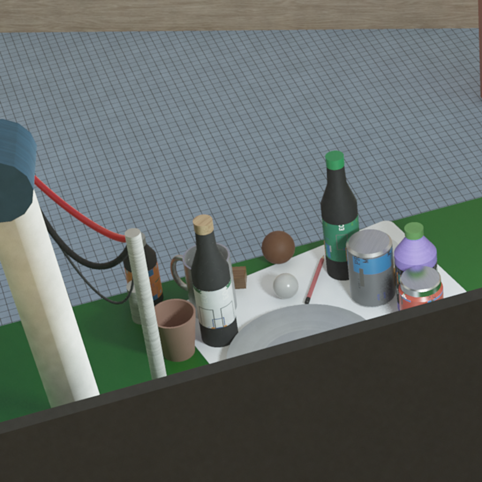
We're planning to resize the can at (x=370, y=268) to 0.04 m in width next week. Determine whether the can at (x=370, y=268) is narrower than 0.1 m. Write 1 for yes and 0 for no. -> 1
